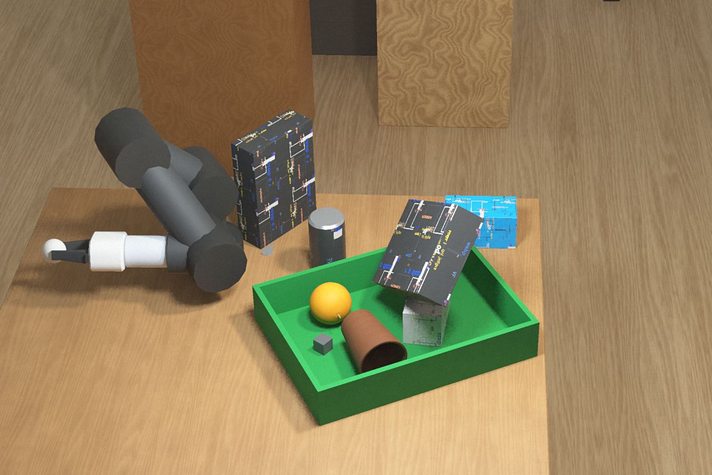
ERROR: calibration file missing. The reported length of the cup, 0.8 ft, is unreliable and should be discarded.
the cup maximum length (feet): 0.3
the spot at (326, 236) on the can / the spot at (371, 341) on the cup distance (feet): 0.9
